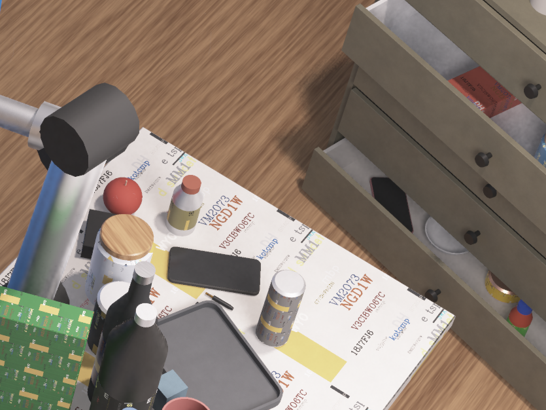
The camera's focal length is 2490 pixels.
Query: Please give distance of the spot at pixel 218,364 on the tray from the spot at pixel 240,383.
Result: 0.05 m.
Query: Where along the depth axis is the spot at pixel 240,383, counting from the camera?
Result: 3.8 m.
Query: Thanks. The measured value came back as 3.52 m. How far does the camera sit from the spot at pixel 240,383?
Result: 3.52 m.
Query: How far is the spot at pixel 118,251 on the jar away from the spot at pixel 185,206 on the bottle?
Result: 0.2 m.
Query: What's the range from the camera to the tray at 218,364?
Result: 3.53 m.
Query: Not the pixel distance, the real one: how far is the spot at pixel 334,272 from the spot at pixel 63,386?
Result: 0.58 m.
